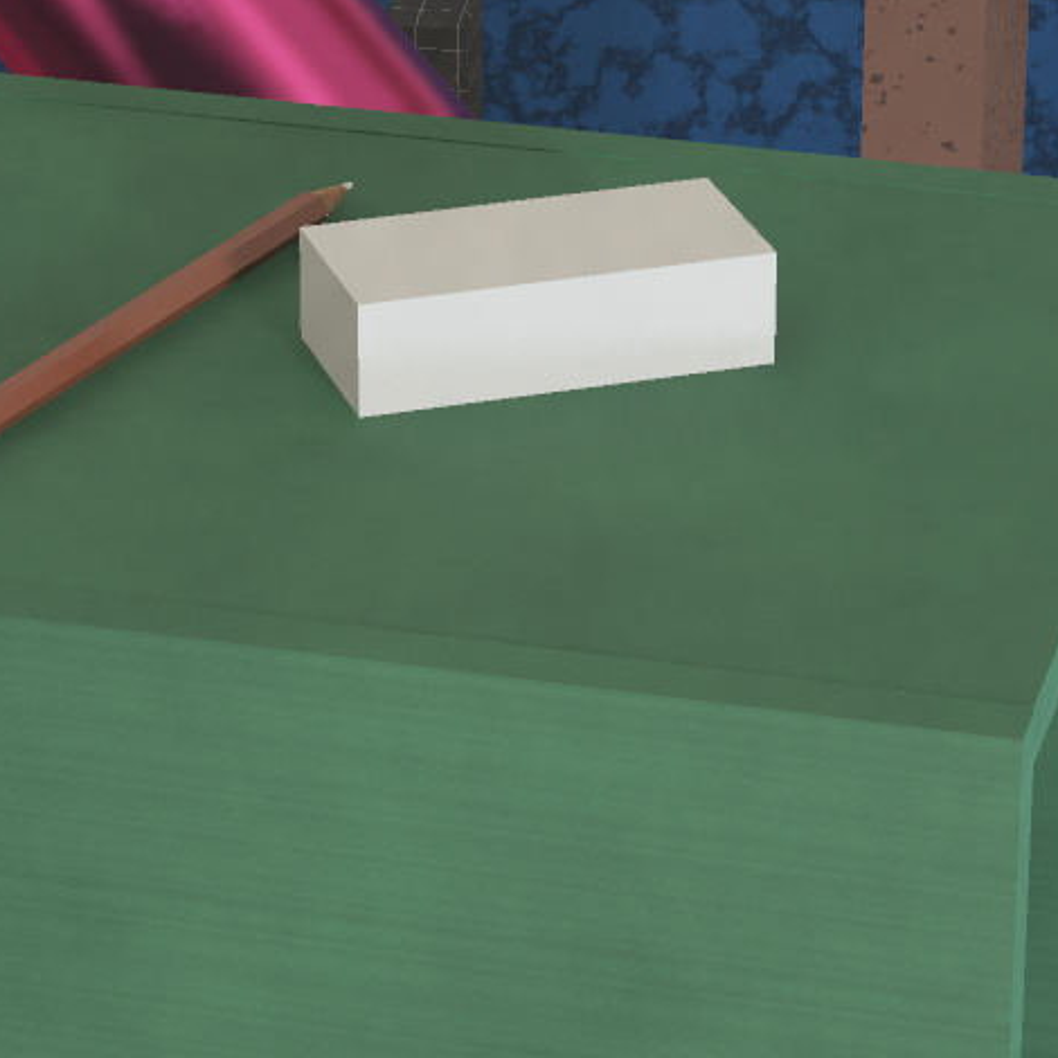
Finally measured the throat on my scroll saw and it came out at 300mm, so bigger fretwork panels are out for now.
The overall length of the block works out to 86mm.
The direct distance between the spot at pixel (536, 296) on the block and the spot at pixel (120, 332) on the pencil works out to 78mm.
